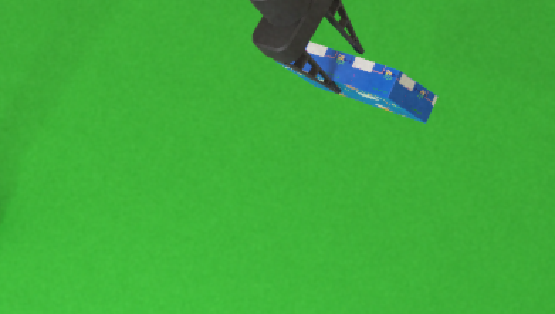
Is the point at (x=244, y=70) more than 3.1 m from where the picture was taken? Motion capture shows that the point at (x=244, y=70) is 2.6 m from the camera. No.
